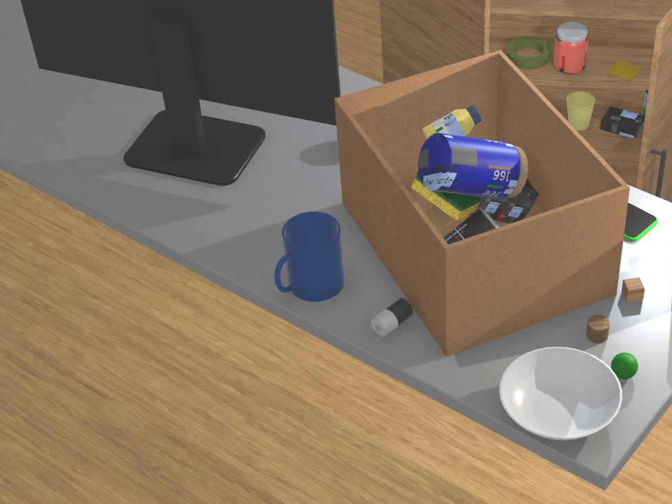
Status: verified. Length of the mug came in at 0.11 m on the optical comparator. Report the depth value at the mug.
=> 1.56 m
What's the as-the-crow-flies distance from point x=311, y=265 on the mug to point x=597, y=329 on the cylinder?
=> 0.35 m
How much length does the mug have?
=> 0.11 m
